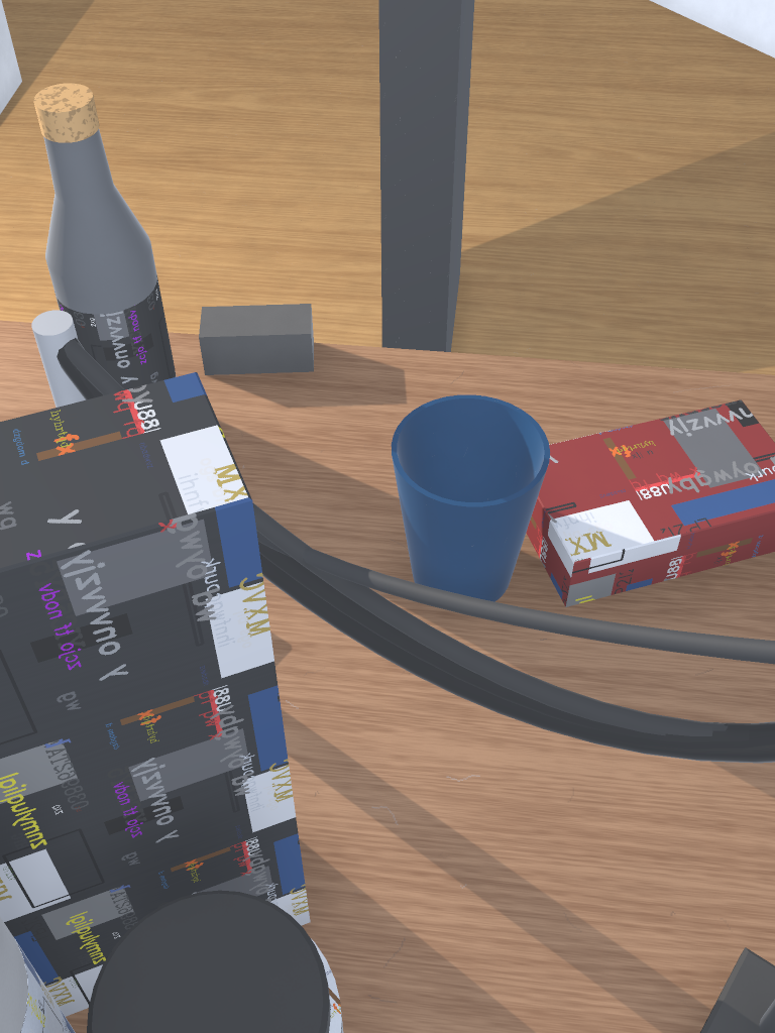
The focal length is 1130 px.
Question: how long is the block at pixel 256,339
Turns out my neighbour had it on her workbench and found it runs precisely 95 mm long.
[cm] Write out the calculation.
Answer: True size = 9.5 cm (from the question)
Answer: 9.5 cm
